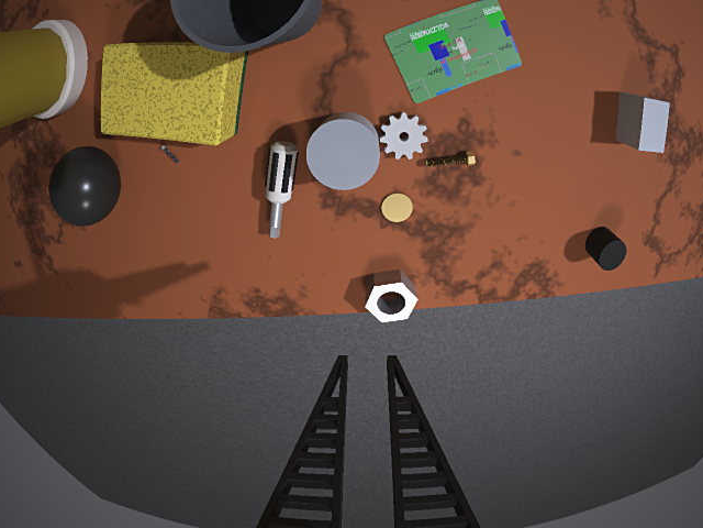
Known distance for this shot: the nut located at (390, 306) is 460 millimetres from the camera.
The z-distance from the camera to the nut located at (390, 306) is 460 millimetres.
